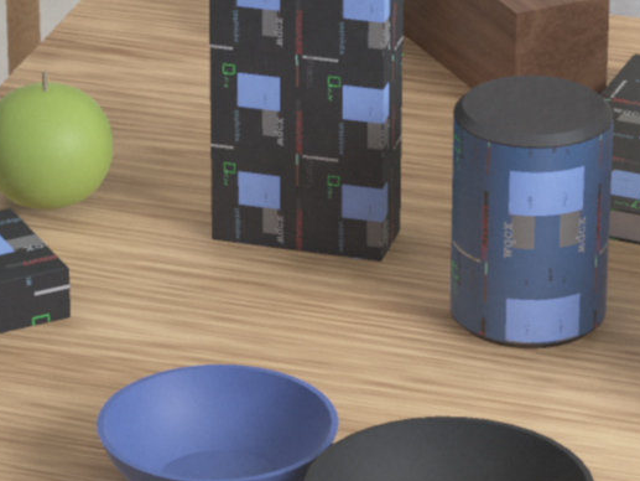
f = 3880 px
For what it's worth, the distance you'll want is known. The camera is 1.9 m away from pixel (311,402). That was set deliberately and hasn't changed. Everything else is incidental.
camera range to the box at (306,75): 2.07 m
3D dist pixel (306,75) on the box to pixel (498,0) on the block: 0.22 m
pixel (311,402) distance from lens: 1.9 m
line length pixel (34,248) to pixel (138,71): 0.3 m
